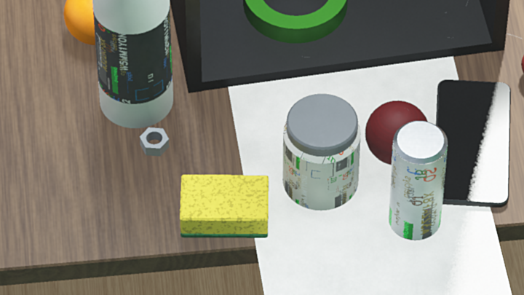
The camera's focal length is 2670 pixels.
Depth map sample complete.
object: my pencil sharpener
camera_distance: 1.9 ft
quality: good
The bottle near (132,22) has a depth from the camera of 8.6 ft.
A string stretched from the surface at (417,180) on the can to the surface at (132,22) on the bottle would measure 1.1 ft.
